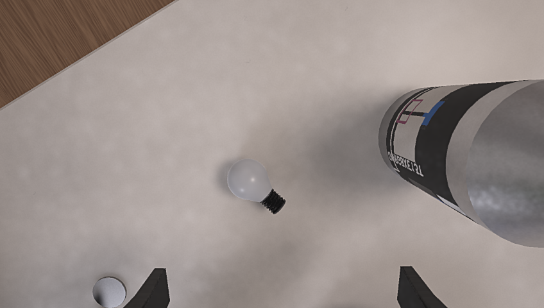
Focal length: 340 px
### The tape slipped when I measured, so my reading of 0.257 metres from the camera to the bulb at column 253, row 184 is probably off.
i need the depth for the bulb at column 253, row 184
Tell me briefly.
Its depth is about 0.196 metres.

